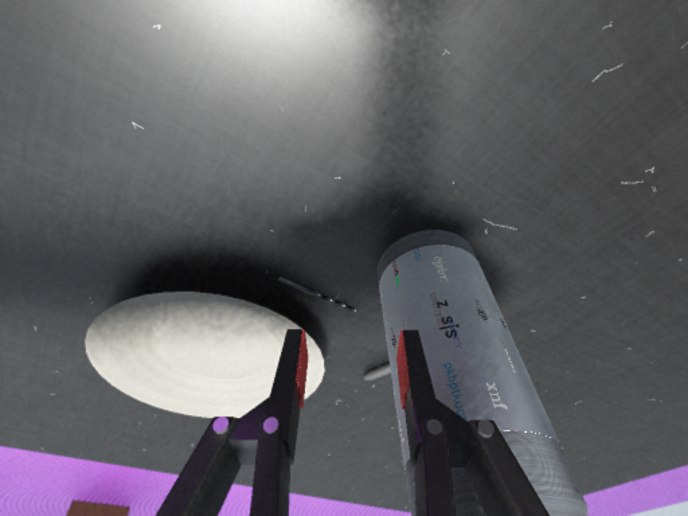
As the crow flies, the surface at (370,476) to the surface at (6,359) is 46.7 centimeters.
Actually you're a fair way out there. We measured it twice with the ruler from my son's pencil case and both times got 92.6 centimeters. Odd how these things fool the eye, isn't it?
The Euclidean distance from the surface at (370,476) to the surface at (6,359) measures 92.6 centimeters.
